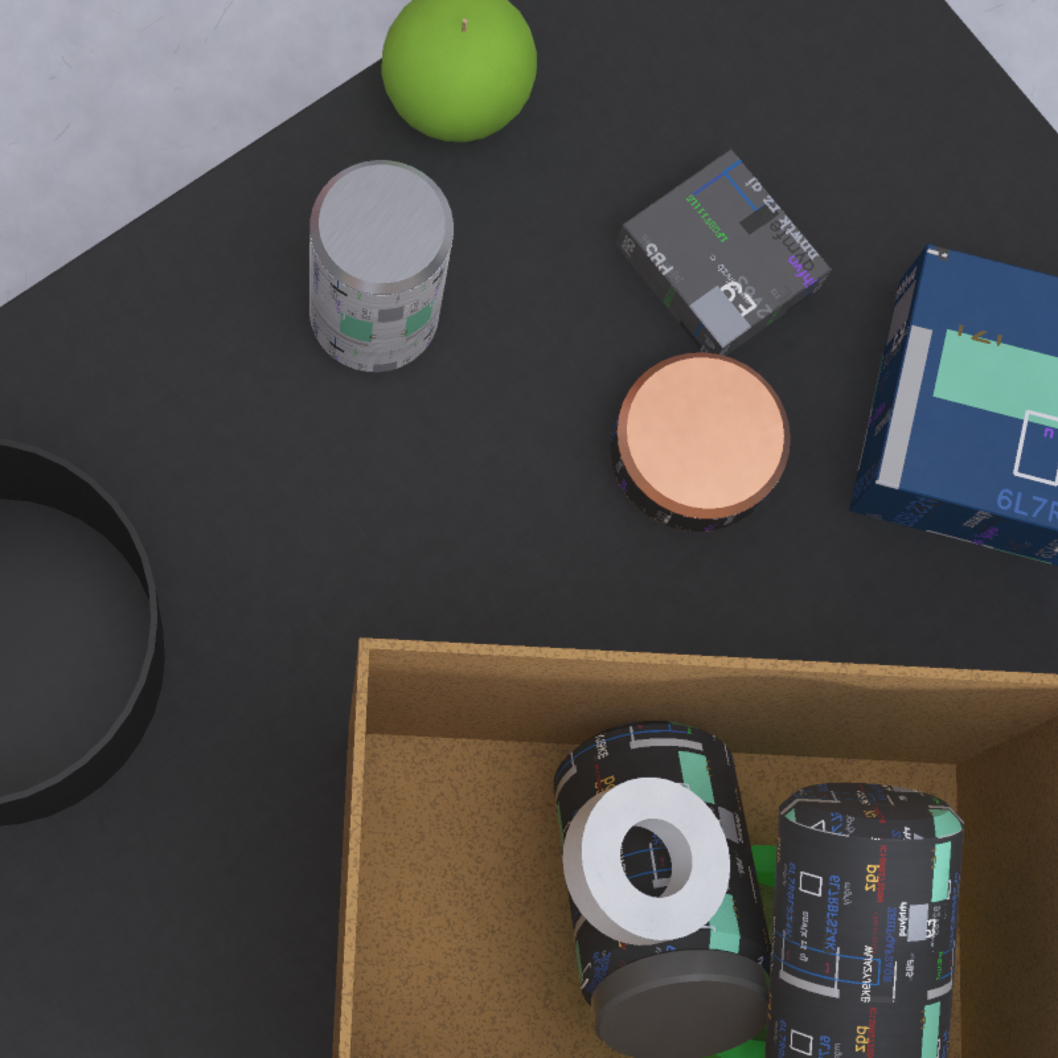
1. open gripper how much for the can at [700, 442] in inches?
3.3
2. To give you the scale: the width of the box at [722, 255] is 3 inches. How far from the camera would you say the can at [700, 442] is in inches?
42.4
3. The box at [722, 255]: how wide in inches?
3
